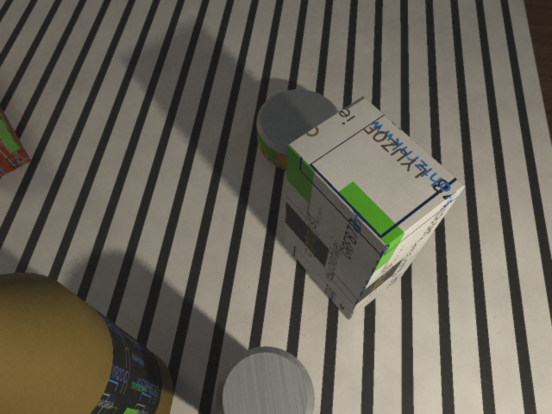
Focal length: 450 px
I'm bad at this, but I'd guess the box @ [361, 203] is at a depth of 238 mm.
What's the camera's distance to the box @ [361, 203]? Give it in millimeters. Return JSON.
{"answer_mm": 263}

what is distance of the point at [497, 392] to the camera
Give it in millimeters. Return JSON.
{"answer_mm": 363}

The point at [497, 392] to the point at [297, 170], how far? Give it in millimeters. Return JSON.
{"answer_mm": 248}

